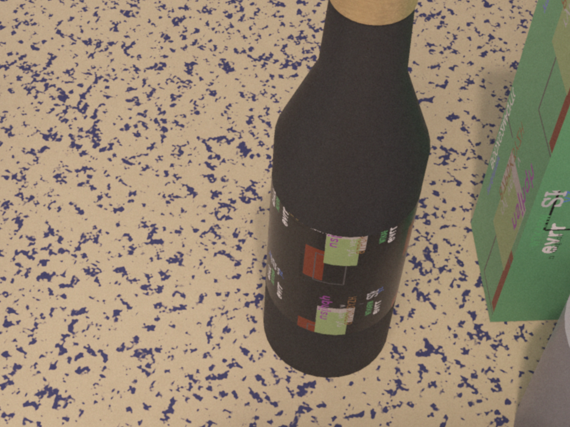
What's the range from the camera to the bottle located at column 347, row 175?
In camera coordinates, the bottle located at column 347, row 175 has a depth of 42.3 cm.

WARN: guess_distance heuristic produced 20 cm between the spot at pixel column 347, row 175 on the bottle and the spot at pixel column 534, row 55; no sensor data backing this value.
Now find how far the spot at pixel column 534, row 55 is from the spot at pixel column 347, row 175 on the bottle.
Measured point to point, the spot at pixel column 347, row 175 on the bottle and the spot at pixel column 534, row 55 are 10.8 cm apart.

